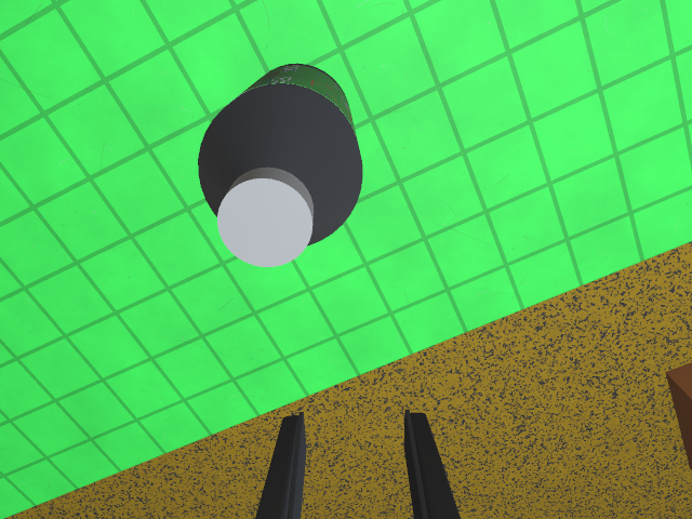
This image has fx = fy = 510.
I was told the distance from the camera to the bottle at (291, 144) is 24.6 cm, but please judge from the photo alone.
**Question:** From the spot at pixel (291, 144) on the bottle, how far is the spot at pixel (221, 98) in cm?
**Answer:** Roughly 17.2 cm in a straight line.

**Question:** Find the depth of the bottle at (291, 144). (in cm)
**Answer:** About 18.4 cm from the camera.

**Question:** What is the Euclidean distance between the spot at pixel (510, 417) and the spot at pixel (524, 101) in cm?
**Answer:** That's roughly 132.1 cm.

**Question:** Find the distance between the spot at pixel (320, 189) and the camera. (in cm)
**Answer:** Looks like 18.7 cm.

